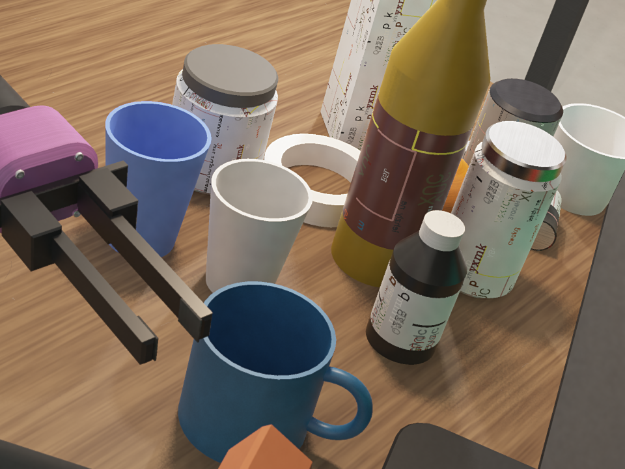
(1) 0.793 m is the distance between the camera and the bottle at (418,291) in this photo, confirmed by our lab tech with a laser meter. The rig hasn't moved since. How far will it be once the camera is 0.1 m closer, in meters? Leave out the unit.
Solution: 0.693
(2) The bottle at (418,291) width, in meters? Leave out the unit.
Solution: 0.054
